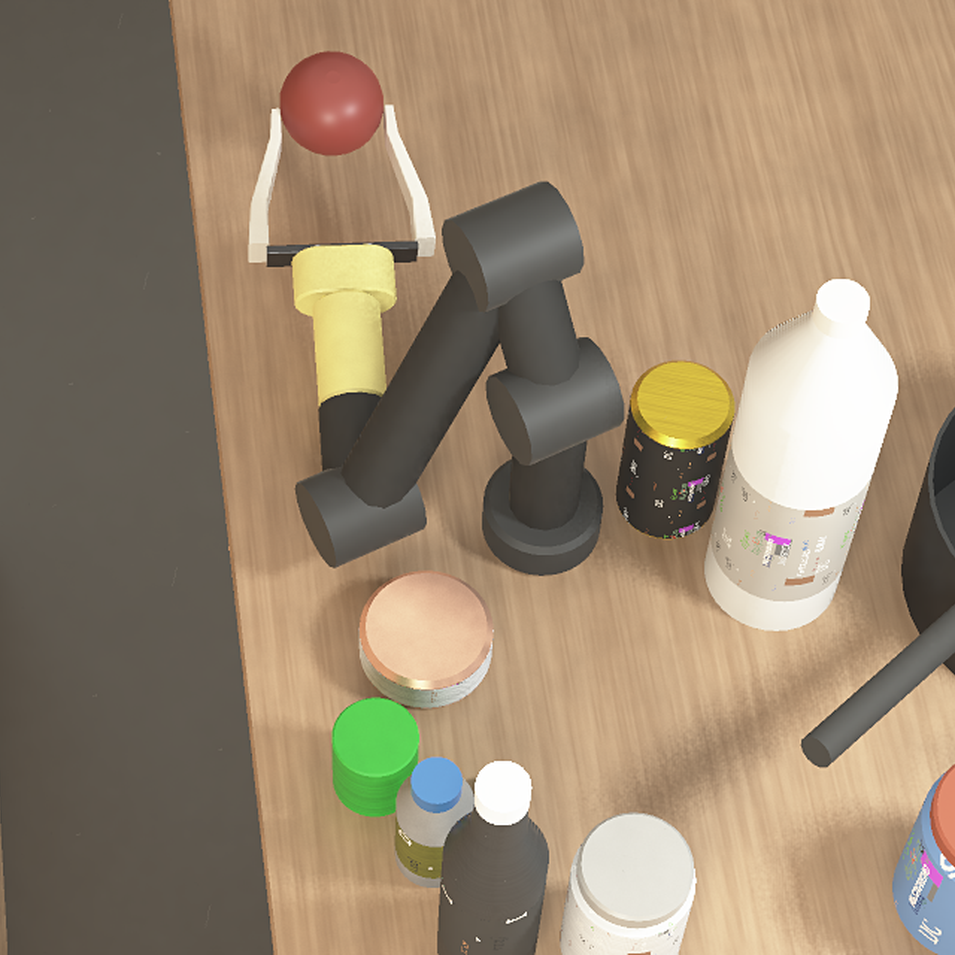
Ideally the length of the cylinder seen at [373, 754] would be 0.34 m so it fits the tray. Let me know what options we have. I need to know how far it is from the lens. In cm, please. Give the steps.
Physical span ≈ 7.4 cm
Endpoints: (375, 699), (375, 815)
Span in pixels = 815 − 699 = 116 px
Focal length ≈ 2690 px
Distance from the camera = focal length × physical span / span in pixels = 2690 × 7.4 / 116 = 171.6 cm
